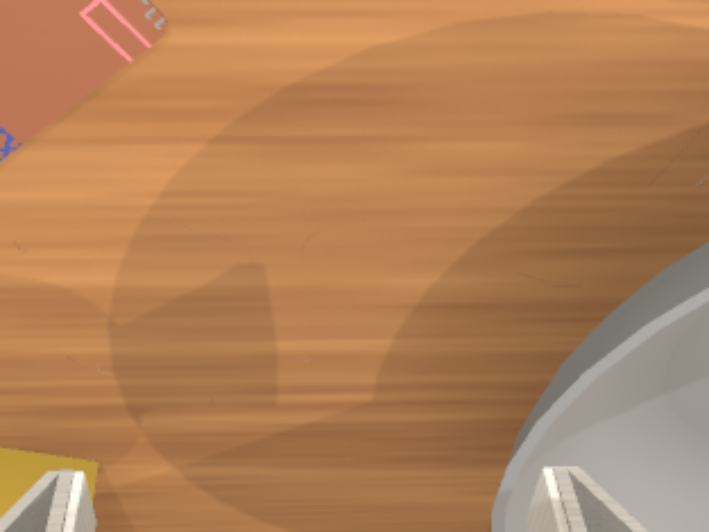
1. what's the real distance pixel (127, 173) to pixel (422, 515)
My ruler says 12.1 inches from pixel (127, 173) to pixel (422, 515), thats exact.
12.1 inches
